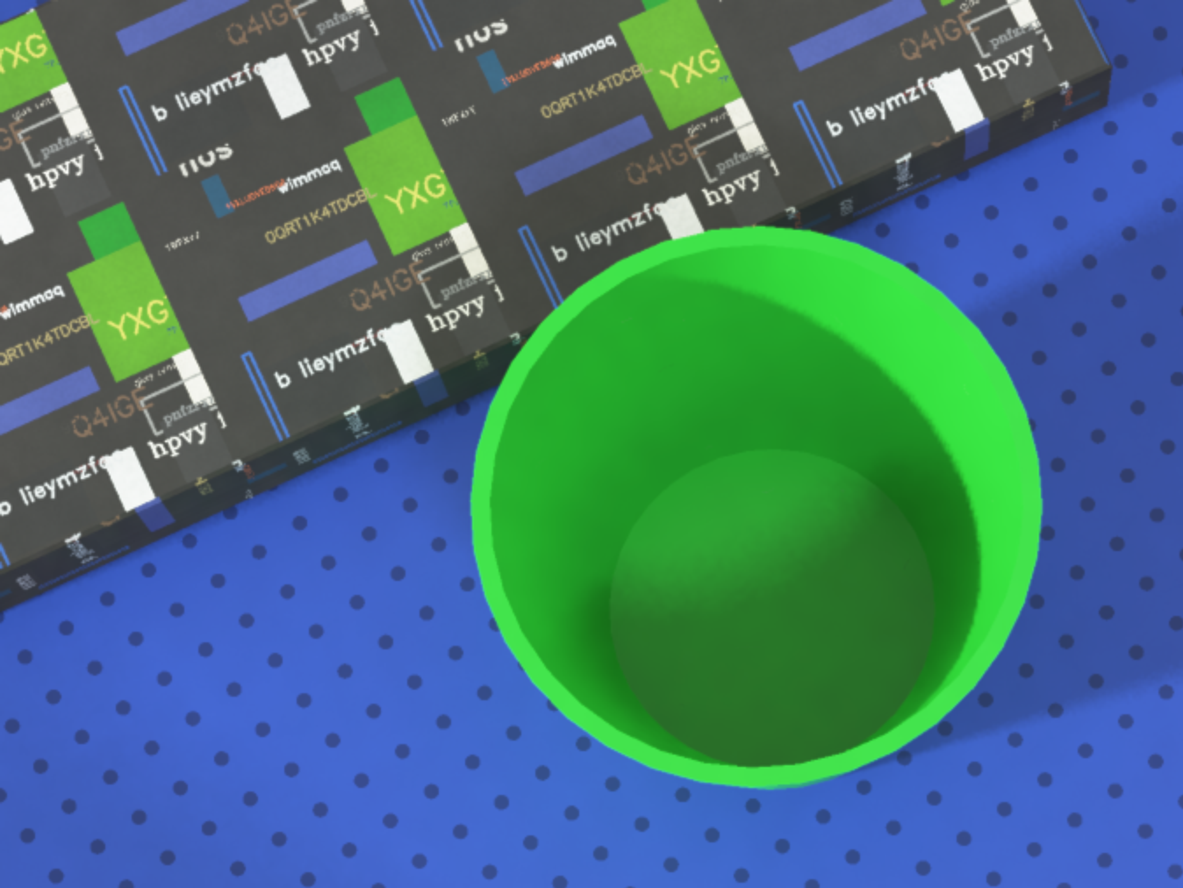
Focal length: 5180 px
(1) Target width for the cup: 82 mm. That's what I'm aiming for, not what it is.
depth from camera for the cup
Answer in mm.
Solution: 914 mm
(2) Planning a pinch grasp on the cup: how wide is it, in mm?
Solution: 90 mm
